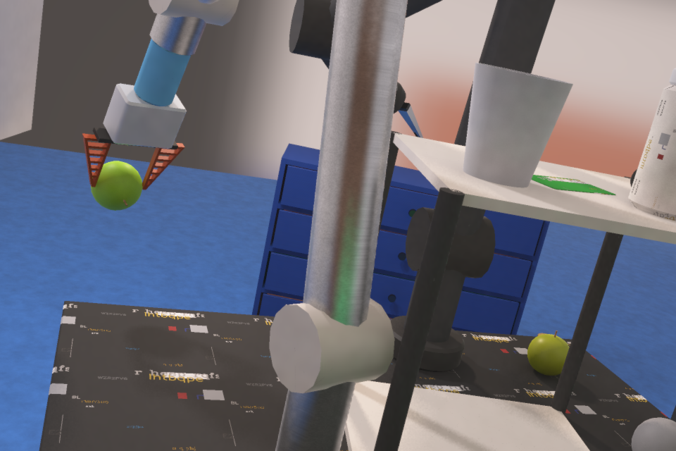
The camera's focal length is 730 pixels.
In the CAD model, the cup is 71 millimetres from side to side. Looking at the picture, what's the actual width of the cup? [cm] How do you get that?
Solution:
True size = 7.1 cm (given)
So the width is 7.1 cm.
